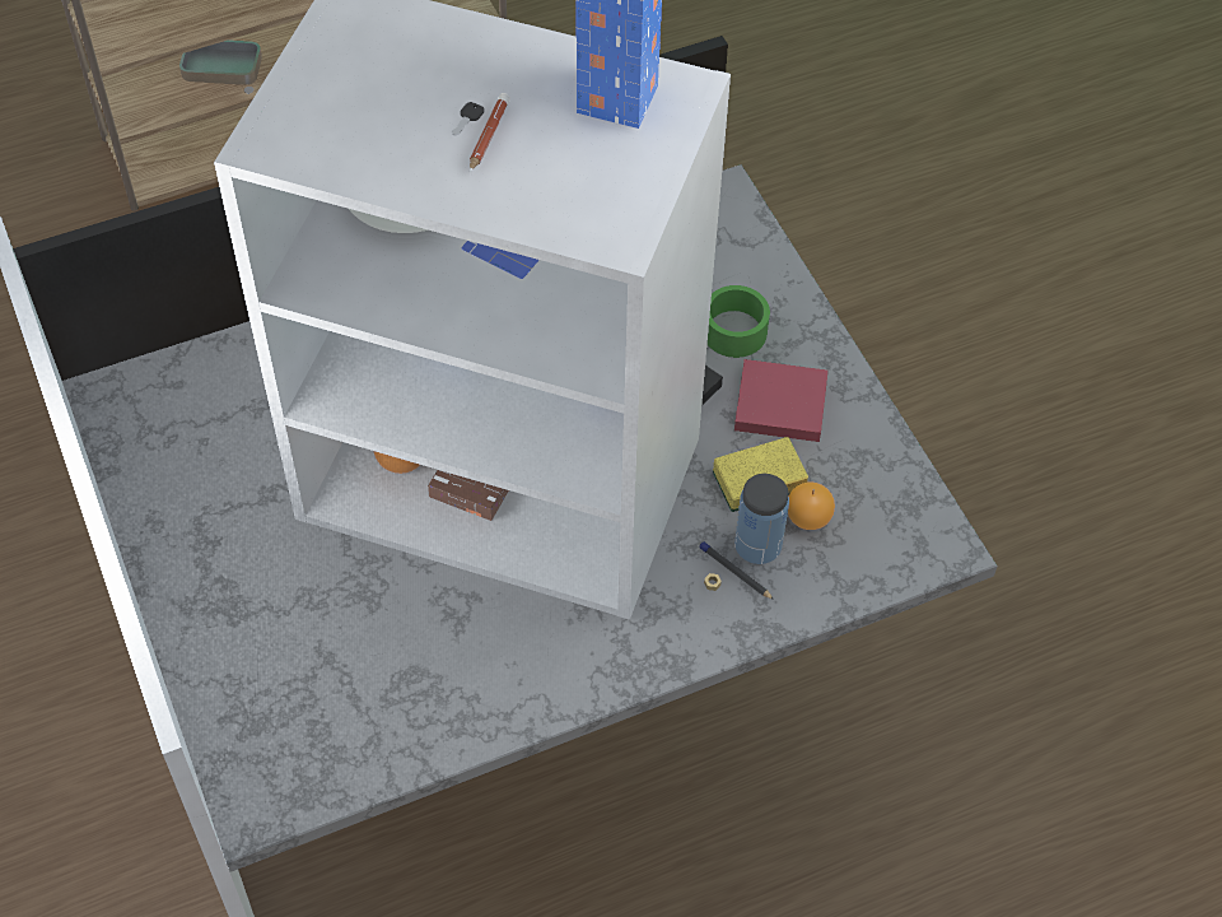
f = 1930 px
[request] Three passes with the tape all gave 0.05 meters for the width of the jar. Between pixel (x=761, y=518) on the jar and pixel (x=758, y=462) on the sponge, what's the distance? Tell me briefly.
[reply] I get 0.14 meters.
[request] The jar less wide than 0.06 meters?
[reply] yes
